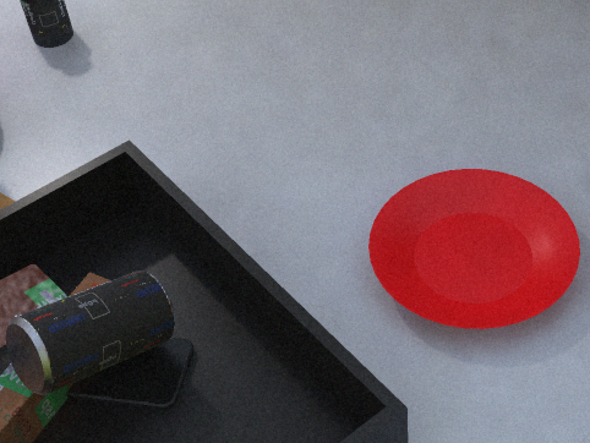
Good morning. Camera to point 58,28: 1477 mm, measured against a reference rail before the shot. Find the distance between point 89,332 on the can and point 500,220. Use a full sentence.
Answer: The segment joining point 89,332 on the can and point 500,220 has a length of 478 mm.
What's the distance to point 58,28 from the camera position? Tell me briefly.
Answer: The scene depth at point 58,28 is 1477 mm.
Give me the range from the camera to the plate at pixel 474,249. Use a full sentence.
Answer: Seen from the camera, the plate at pixel 474,249 lies at a depth of 1174 mm.
